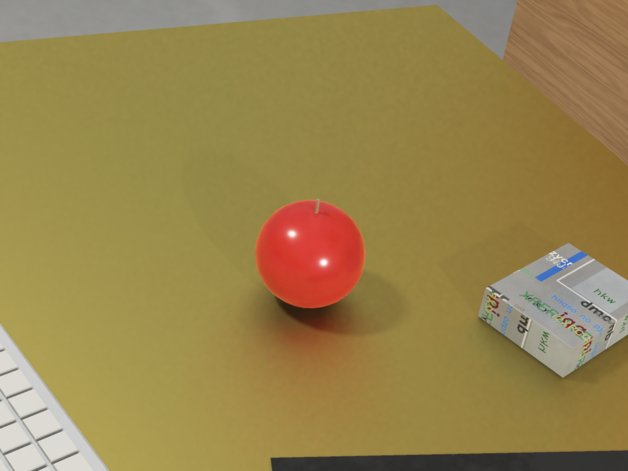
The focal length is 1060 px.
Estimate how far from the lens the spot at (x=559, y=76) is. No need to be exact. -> 120 centimeters.
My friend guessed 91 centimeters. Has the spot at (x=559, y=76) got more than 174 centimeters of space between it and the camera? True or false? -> False.
